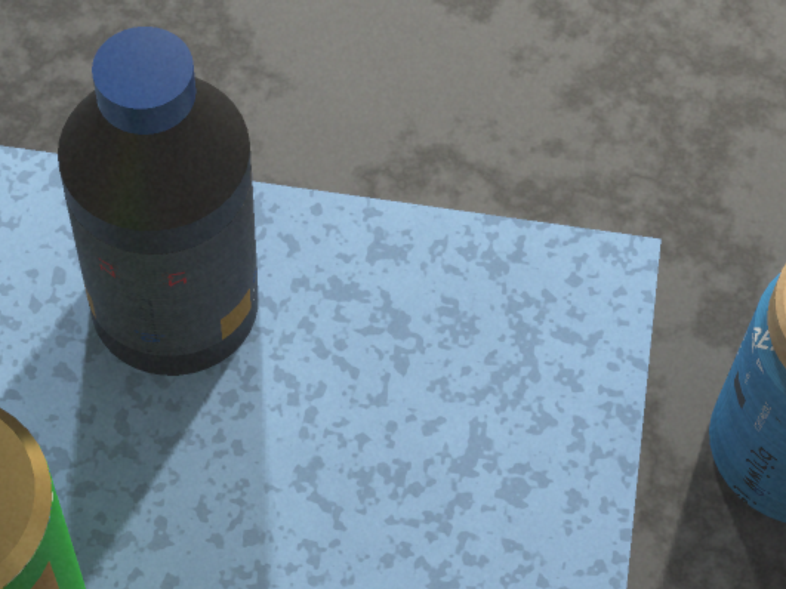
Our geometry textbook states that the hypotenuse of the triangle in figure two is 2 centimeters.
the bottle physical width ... 5.8 centimeters
